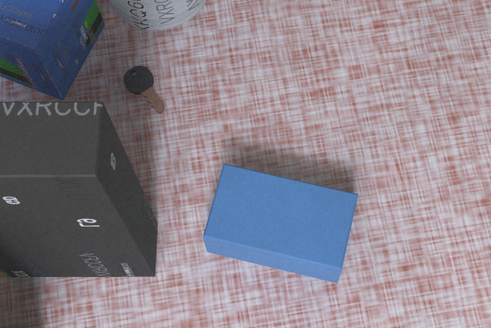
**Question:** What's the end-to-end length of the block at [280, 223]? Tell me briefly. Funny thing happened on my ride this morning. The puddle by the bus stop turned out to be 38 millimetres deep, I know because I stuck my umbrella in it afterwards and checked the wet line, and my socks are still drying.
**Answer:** Roughly 86 millimetres at its longest.

